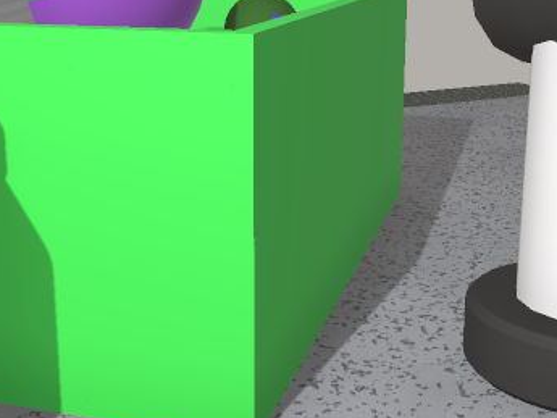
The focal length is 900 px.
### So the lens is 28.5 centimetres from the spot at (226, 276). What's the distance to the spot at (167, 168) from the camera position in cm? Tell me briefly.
The depth of the spot at (167, 168) is 28 centimetres.

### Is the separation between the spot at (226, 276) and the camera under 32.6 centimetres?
Yes.

